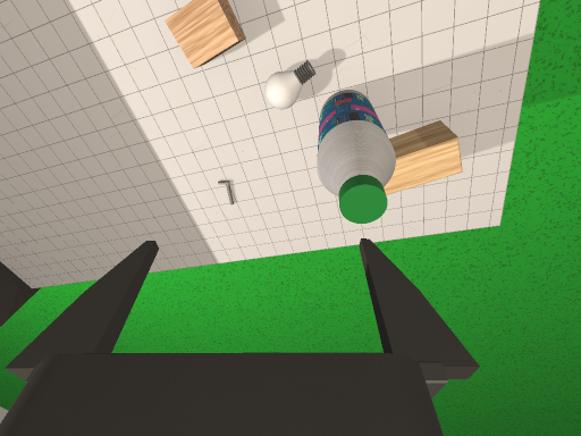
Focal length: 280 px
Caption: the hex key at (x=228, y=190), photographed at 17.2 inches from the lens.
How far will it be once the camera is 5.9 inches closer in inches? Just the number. 11.3
